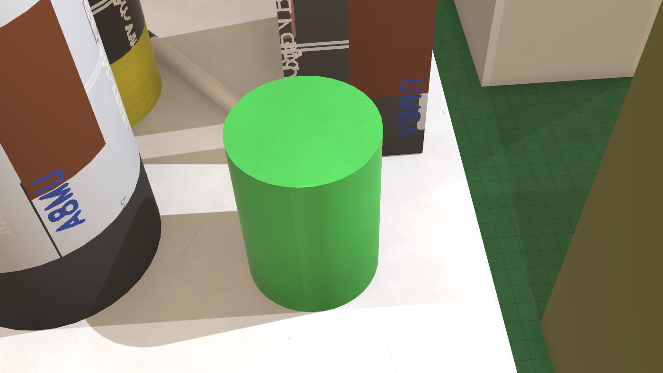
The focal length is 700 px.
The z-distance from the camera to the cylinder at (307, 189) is 22.2 cm.
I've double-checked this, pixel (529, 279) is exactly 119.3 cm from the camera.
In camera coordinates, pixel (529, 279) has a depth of 119.3 cm.
